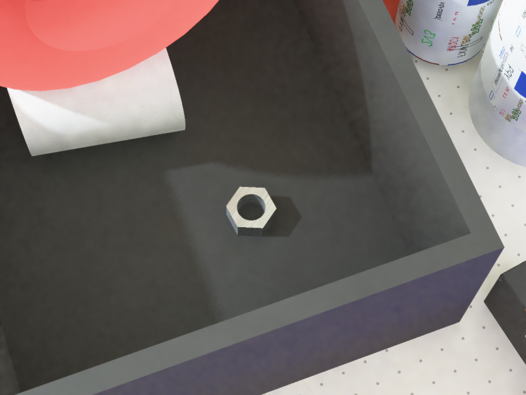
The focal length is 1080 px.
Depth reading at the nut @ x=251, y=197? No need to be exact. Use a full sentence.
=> The camera sees the nut @ x=251, y=197 at a depth of 64 cm.
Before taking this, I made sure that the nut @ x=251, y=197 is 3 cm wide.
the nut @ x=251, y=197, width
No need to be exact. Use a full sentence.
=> The true width of the nut @ x=251, y=197 is 3 cm.
